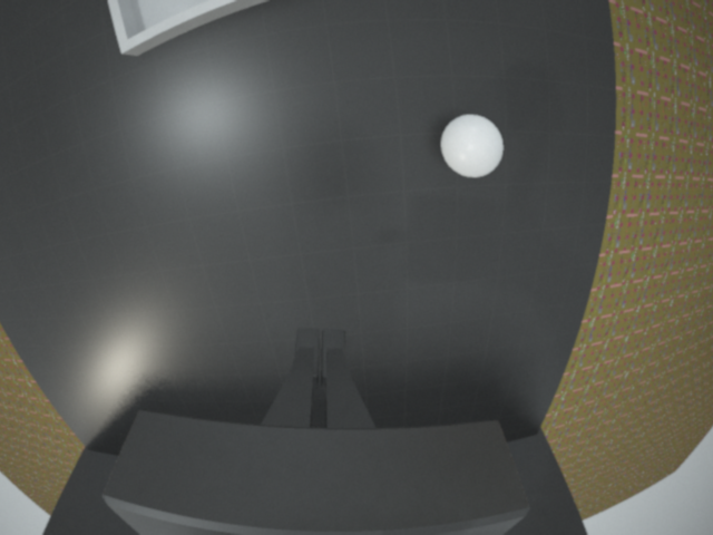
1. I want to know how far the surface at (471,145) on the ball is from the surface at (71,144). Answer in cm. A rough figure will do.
Just about 32 centimetres.
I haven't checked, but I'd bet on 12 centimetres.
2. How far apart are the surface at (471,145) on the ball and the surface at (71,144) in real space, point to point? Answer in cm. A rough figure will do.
Approximately 32 centimetres.
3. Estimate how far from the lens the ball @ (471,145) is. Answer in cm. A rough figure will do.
21 centimetres.
